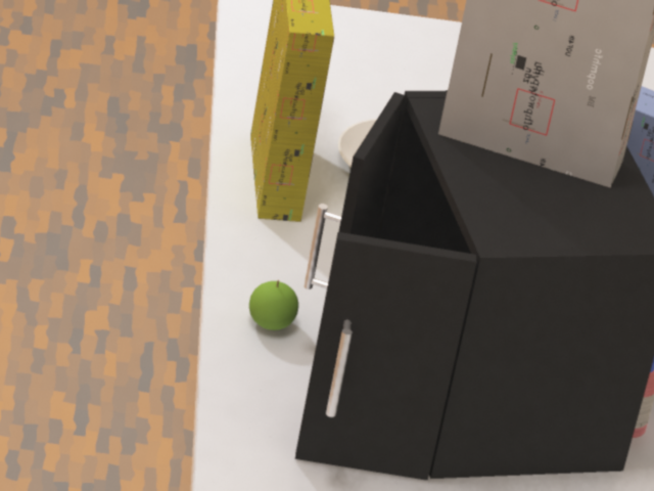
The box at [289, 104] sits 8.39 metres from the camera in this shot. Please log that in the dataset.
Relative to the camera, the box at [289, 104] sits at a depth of 8.39 metres.
